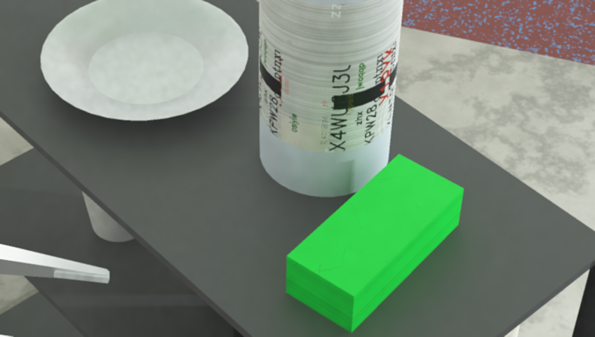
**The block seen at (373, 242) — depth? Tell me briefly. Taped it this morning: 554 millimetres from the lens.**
554 millimetres from the camera.

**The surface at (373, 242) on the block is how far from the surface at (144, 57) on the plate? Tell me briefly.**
I get 192 millimetres.

